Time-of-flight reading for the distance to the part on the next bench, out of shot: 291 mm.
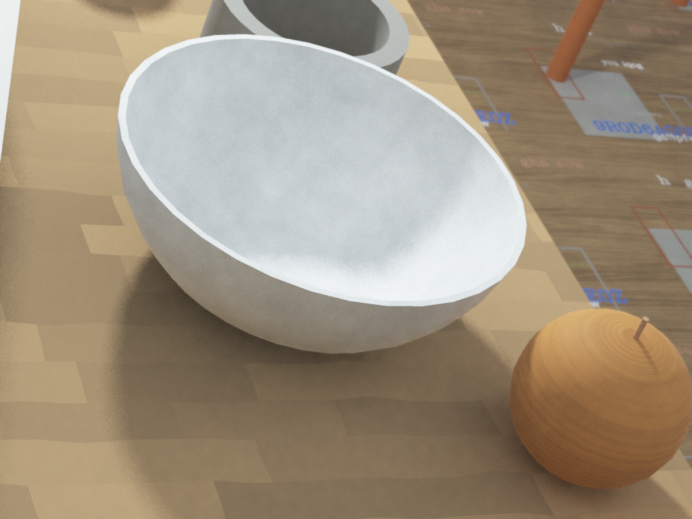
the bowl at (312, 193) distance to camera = 862 mm
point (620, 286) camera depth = 2112 mm
